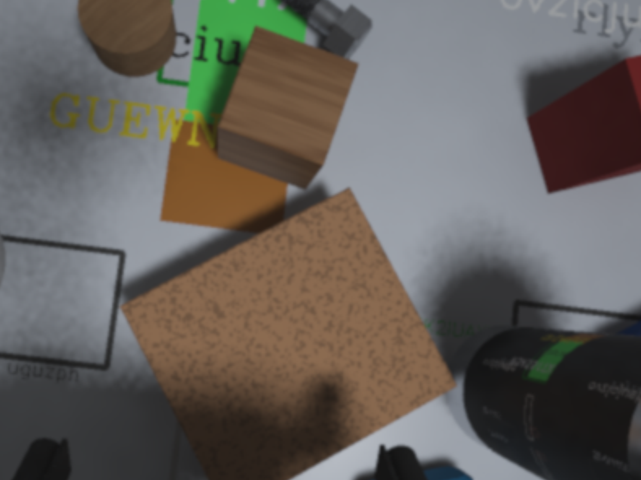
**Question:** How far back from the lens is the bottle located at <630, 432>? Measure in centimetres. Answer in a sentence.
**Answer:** The distance between the lens and the bottle located at <630, 432> is 12.8 centimetres.

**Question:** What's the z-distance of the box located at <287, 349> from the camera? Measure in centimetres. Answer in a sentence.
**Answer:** Relative to the camera, the box located at <287, 349> sits at a depth of 17.8 centimetres.

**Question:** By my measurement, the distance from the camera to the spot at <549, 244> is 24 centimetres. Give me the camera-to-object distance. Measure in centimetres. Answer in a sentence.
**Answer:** The spot at <549, 244> has a depth from the camera of 24 centimetres.

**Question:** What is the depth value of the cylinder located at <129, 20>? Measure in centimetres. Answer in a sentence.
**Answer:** The camera depth at the cylinder located at <129, 20> is 19.3 centimetres.

